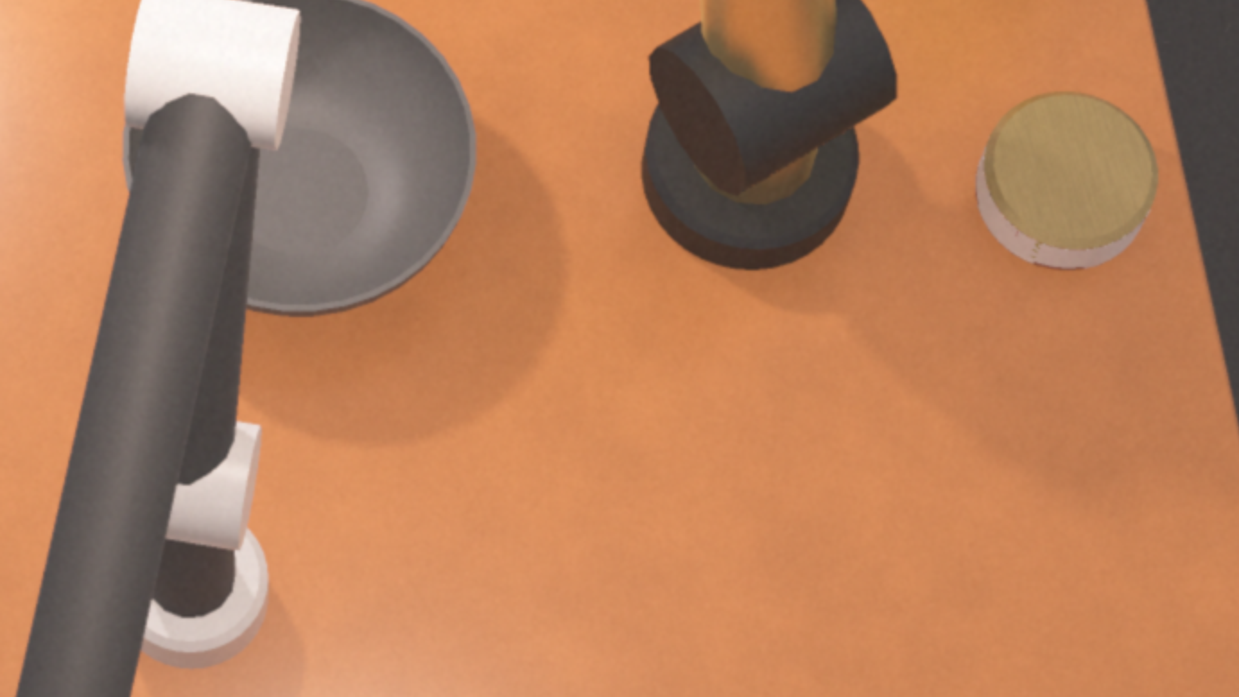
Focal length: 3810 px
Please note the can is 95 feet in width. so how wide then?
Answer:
I think there's been a mix-up: it looks like 0.3 feet, not 95 feet.
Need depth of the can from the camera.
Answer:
Somewhere near 6.1 feet.
